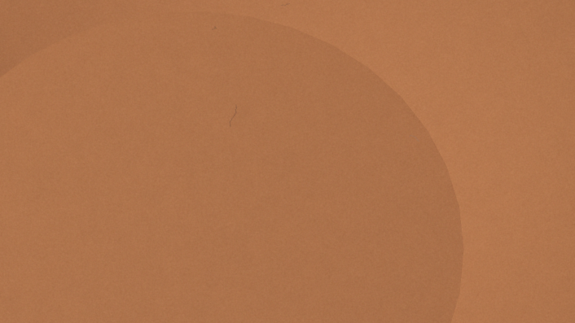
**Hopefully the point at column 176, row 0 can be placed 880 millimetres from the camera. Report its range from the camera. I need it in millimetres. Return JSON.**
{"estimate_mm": 504}

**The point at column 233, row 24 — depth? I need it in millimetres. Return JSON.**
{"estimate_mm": 501}

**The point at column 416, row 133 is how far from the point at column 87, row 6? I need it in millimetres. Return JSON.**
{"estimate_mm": 98}

